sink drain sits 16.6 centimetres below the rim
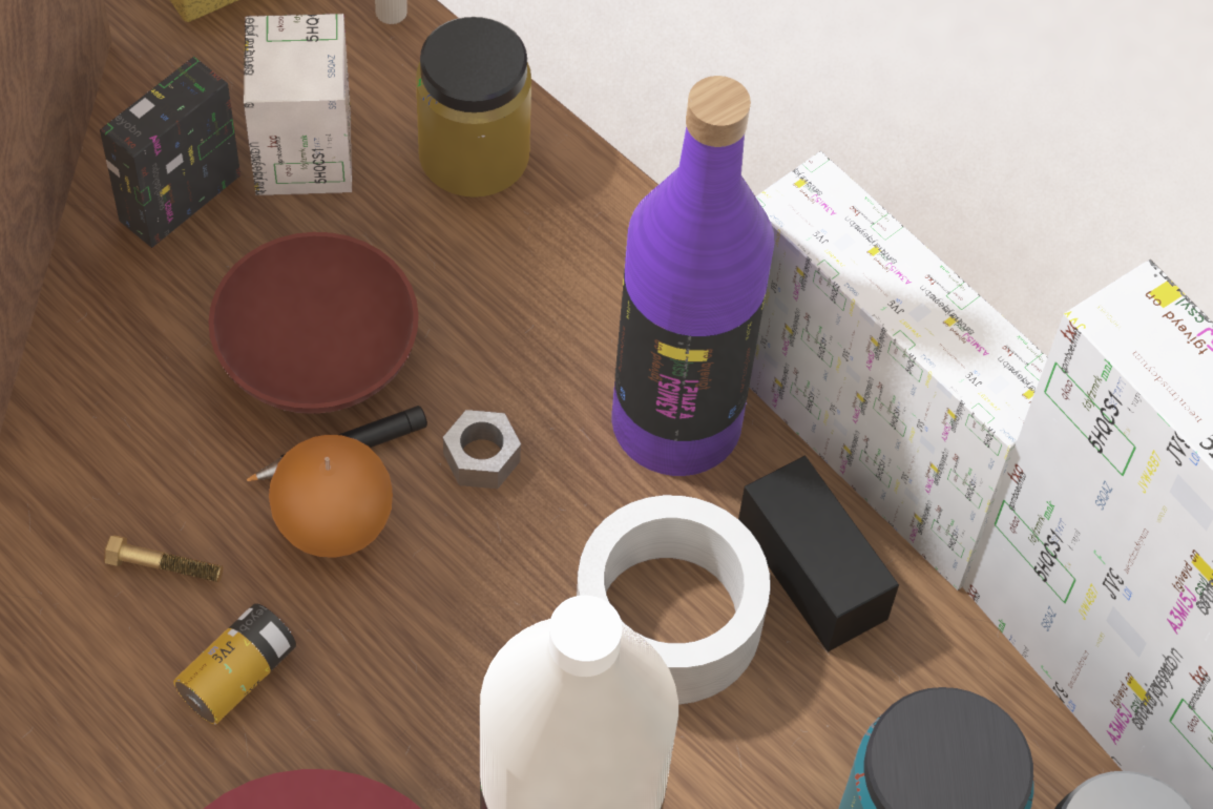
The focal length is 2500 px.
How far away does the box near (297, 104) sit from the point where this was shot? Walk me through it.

Actual size ≈ 6.0 cm
Endpoints: (245, 106), (349, 102)
Apparent size = √((349 − 245)² + (106 − 102)²) = 104 px
Depth = focal length × actual size / apparent size = 2500 × 6.0 / 104 = 144.2 cm
